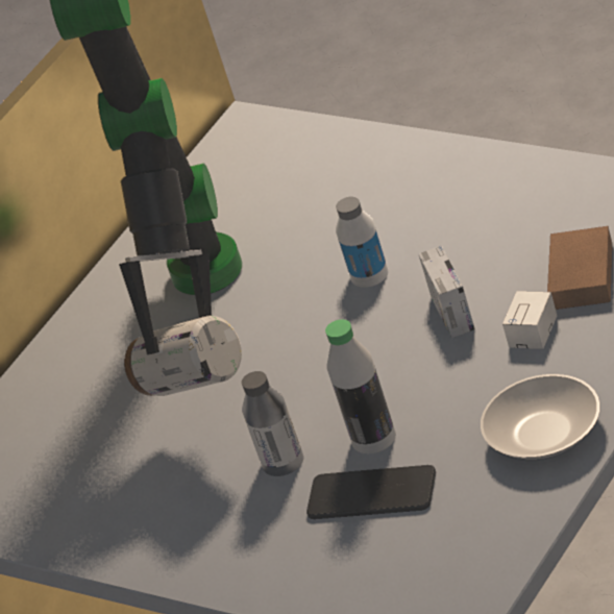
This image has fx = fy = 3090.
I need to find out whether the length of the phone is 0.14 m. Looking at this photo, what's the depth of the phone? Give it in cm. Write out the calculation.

Actual size ≈ 14.6 cm
Edge pixels: (309, 497), (433, 486)
Apparent size = √((433 − 309)² + (497 − 486)²) = 124 px
Depth = focal length × actual size ÷ apparent size = 3090 × 14.6 ÷ 124 = 363.8 cm
